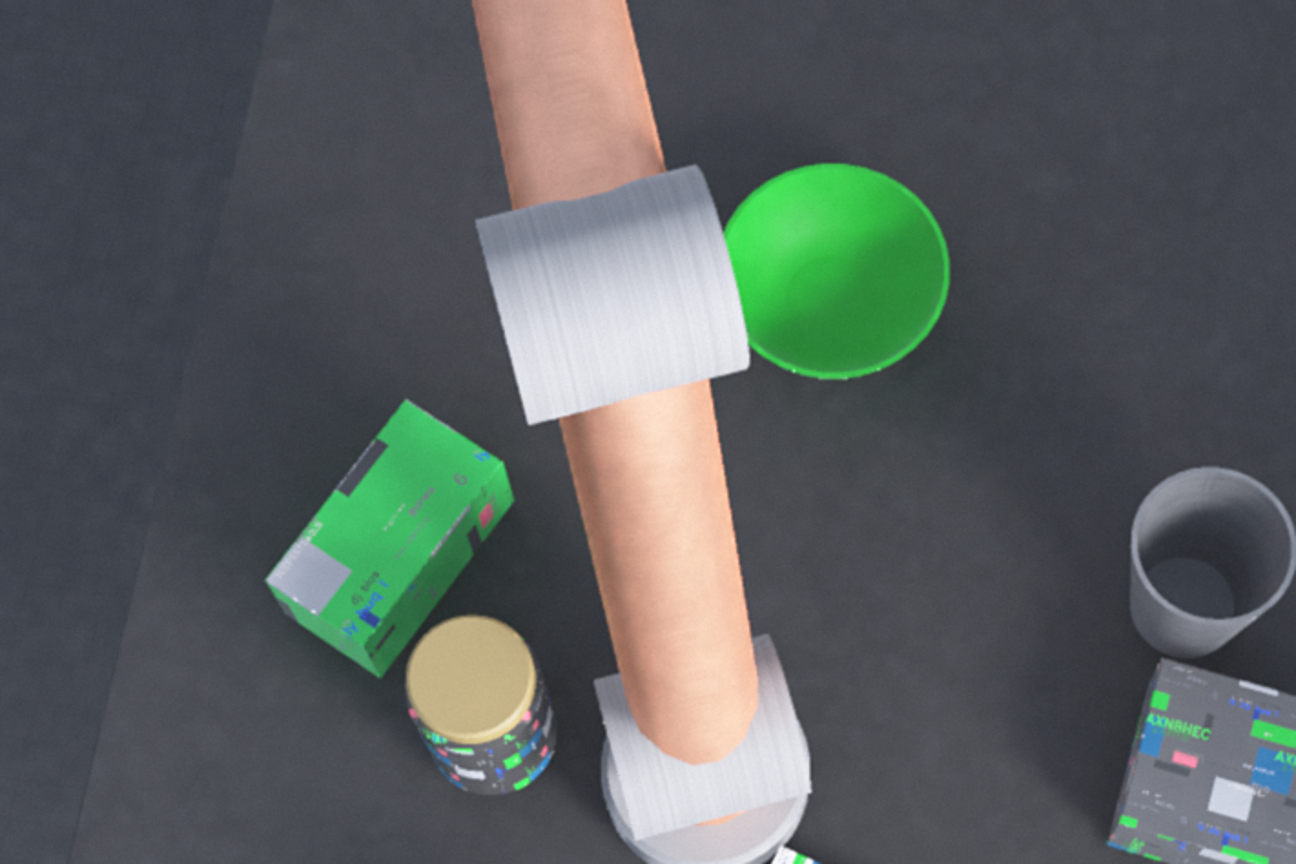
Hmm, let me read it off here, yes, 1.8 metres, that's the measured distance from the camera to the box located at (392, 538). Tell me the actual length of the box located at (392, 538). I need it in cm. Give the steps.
Depth = 180.0 cm, as given
Opposite edges: (318, 635), (466, 439)
Apparent size = √((466 − 318)² + (635 − 439)²) = 246 px
Focal length ≈ 2660 px
Actual size = depth × apparent size / focal length = 180.0 × 246 / 2660 = 16.6 cm
